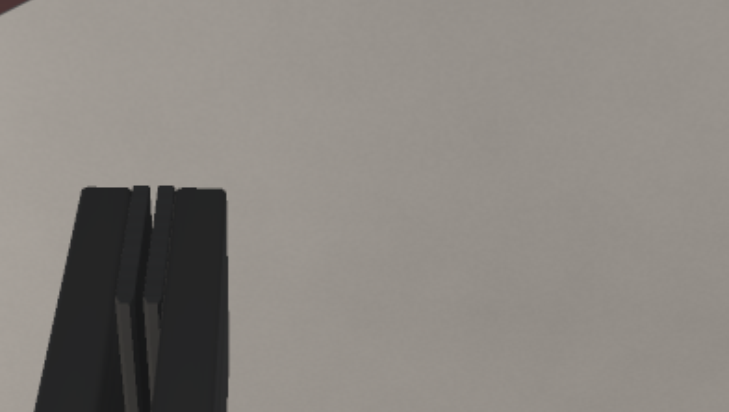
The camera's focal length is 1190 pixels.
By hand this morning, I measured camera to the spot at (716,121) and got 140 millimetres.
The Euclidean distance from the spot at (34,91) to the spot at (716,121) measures 79 millimetres.
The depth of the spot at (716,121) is 140 millimetres.
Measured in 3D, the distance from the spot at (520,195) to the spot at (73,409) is 86 millimetres.
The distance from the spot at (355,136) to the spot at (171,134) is 22 millimetres.
